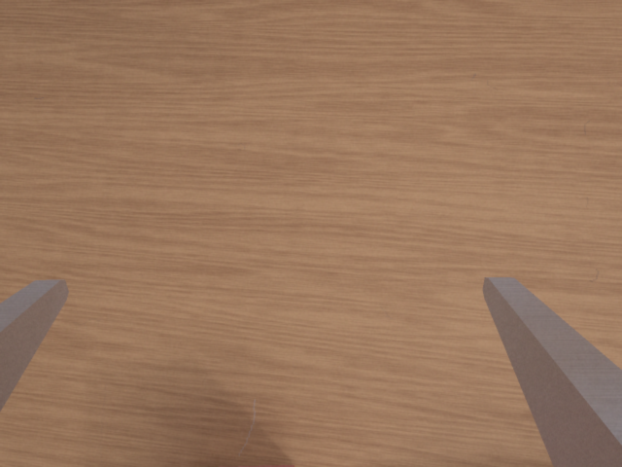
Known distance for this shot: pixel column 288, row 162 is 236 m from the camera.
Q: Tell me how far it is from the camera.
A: Roughly 236mm. The 236 m figure must have the wrong number or unit.
